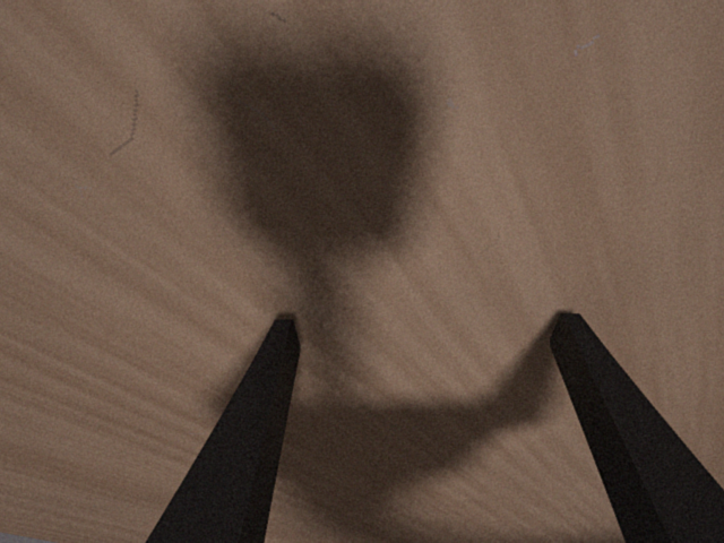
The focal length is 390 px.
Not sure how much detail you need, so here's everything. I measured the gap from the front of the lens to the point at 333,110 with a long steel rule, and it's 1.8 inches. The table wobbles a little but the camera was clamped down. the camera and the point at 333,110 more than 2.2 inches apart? Nope
